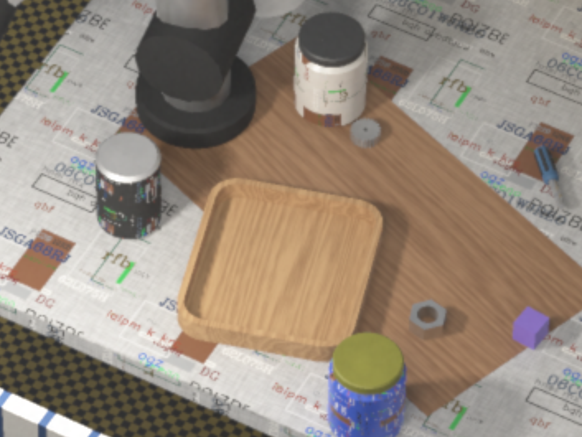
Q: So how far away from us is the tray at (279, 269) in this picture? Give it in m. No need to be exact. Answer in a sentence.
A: Along the camera's viewing axis, the tray at (279, 269) is 5.2 meters out.
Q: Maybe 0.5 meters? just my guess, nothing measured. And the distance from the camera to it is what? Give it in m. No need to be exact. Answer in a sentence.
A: Seen from the camera, the tray at (279, 269) lies at a depth of 5.2 meters.
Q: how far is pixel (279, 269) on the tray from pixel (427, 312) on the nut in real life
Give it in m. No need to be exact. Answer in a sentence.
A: In the real scene, pixel (427, 312) on the nut and pixel (279, 269) on the tray are separated by 0.2 meters, point to point.
